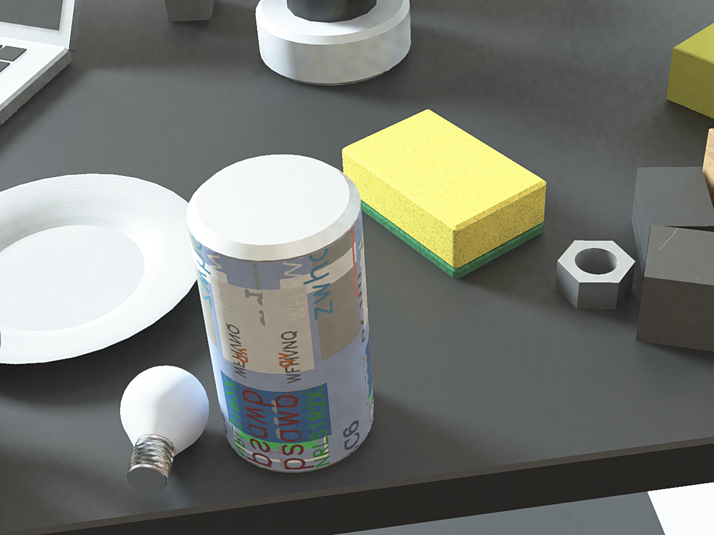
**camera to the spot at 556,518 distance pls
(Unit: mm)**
1408 mm

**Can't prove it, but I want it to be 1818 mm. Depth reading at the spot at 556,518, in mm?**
1408 mm

